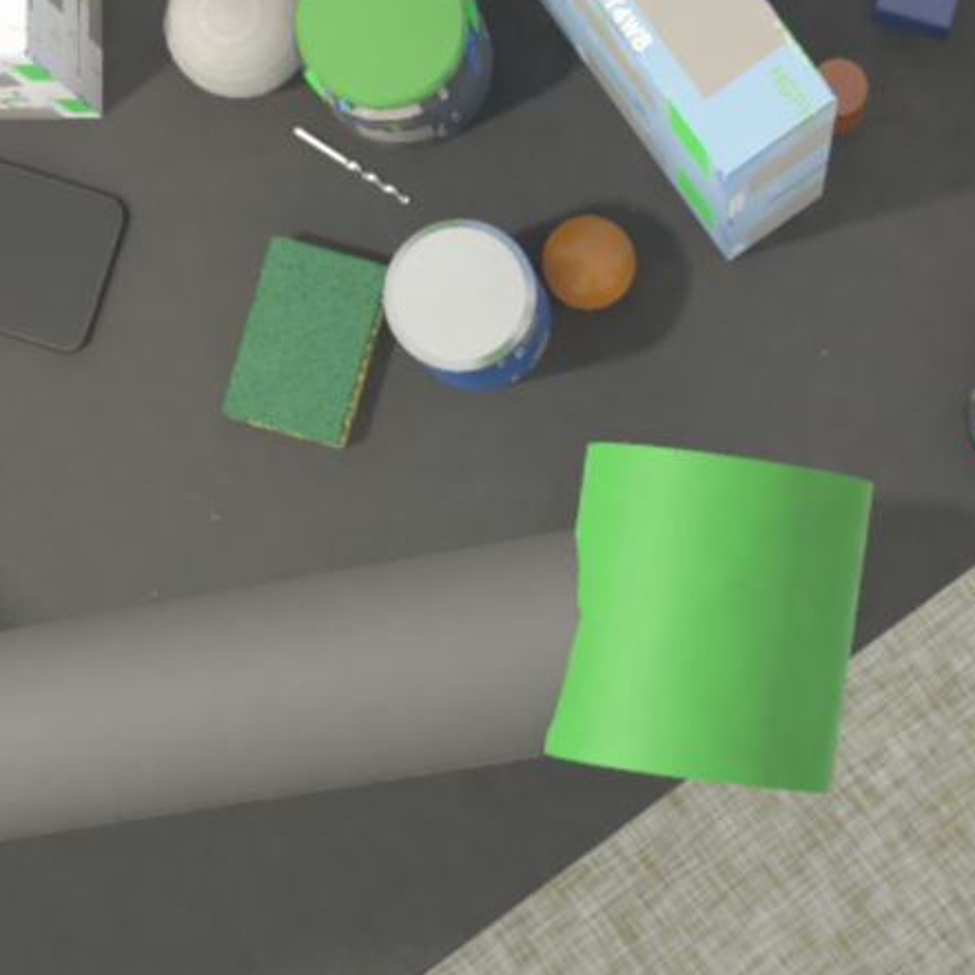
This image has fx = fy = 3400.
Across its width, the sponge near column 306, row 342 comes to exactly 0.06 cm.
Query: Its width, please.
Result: About 0.06 m, going by the photo. Is 0.06 cm a typo?
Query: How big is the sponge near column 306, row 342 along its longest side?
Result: ~0.09 m.
